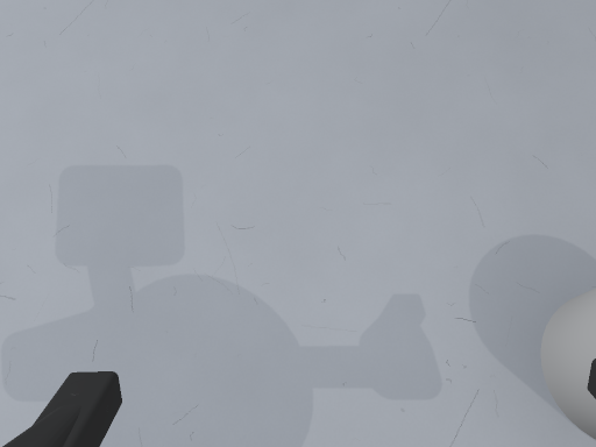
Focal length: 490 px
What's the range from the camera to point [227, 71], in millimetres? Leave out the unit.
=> 229
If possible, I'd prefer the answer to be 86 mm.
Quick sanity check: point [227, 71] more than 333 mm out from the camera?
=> no
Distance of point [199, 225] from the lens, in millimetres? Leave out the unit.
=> 204
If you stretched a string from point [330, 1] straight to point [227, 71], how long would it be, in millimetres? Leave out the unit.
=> 63
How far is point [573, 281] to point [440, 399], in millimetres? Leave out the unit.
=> 68
